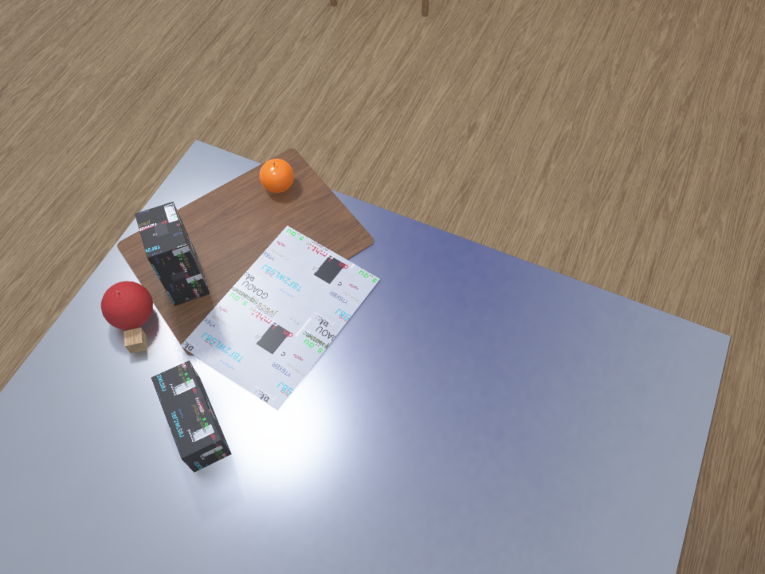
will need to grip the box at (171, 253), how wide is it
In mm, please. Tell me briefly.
Around 71 mm, I'd say.
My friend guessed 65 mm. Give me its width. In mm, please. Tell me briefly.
Maybe 71 mm.
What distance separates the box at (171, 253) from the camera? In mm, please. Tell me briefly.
Maybe 1084 mm.
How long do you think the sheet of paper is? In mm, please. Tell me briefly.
Roughly 294 mm.
